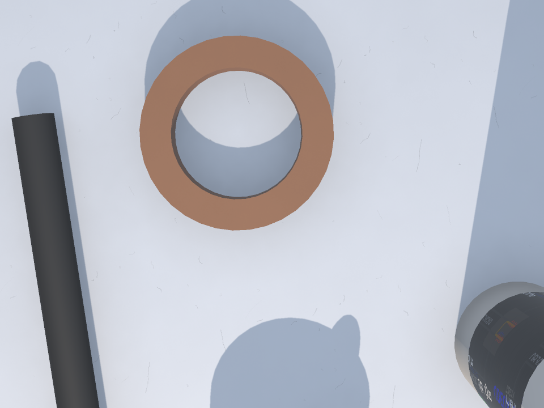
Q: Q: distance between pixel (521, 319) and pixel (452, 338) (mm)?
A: 95
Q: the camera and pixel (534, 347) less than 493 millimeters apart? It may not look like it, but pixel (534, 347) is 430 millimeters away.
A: yes
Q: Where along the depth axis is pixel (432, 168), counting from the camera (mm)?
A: 557
